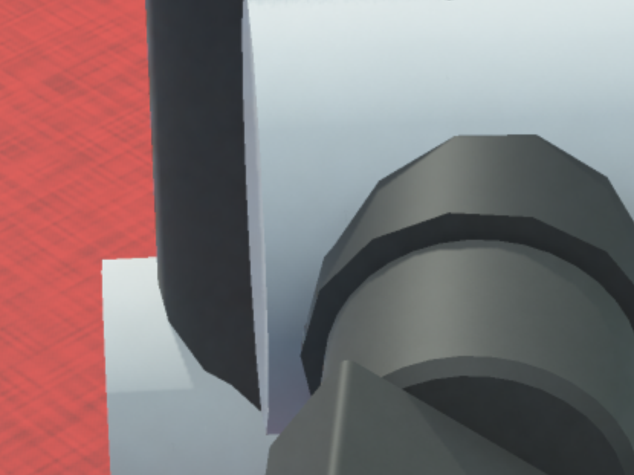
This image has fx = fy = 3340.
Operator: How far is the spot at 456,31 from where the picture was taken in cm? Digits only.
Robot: 78.2
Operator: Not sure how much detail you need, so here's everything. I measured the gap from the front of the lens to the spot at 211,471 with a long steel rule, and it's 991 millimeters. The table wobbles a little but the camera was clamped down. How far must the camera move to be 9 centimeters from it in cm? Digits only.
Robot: 90.1
